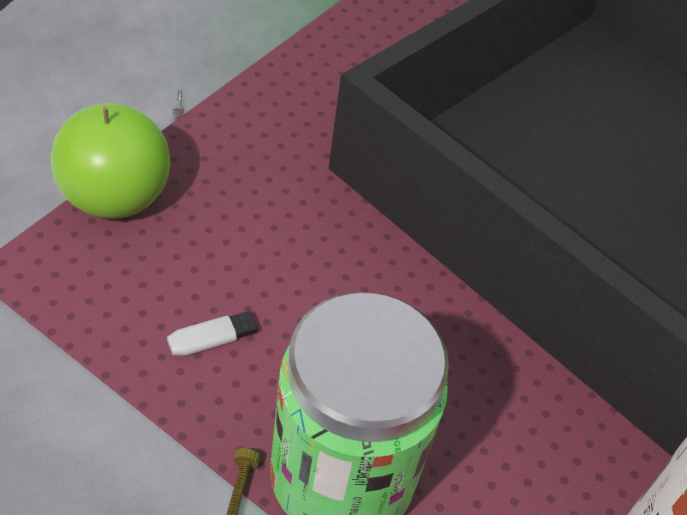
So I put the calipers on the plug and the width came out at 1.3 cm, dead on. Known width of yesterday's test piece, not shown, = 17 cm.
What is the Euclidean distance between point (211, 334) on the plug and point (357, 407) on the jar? about 14.5 cm
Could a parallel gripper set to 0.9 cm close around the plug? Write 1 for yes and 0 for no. 0
